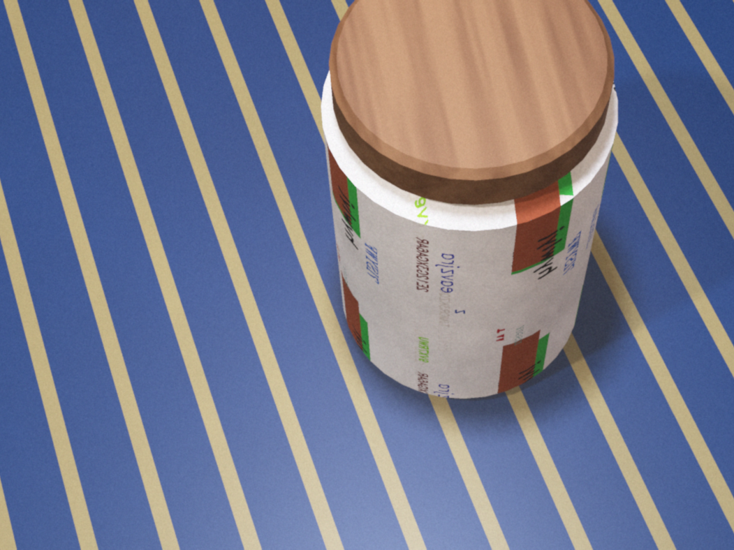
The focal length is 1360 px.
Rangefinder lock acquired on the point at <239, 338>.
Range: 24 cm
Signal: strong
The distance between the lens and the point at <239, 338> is 24 cm.
